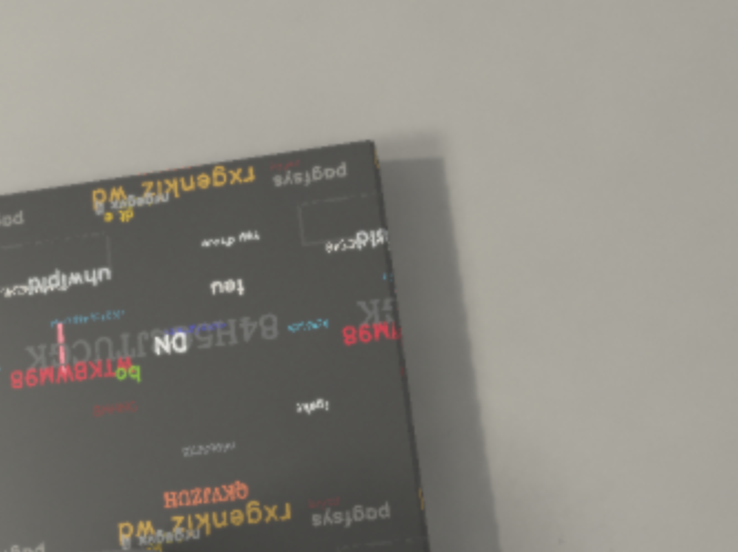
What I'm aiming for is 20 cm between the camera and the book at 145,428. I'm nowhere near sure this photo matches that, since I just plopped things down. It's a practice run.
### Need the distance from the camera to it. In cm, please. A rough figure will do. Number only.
27

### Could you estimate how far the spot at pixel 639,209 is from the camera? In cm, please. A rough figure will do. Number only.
29

